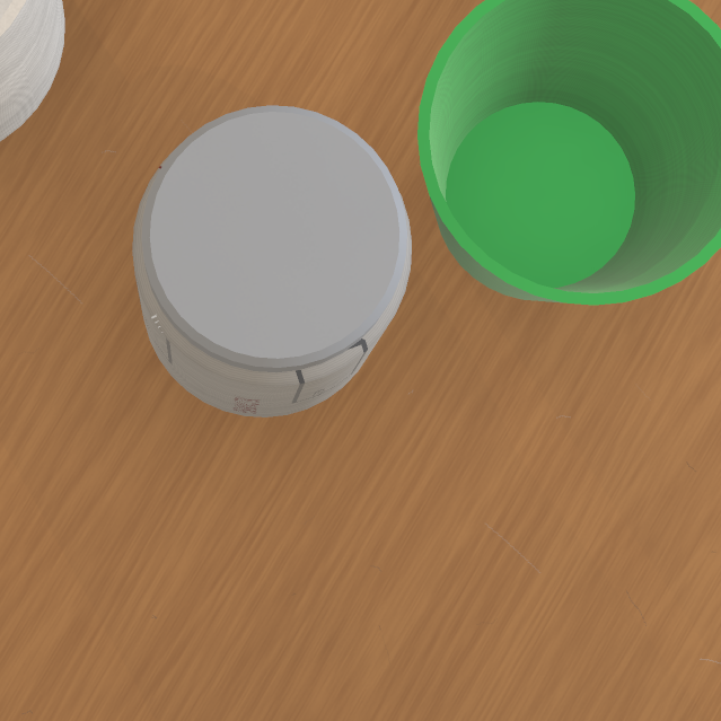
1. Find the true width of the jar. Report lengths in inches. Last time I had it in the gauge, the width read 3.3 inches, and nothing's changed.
3.3
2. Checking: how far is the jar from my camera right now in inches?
26.4
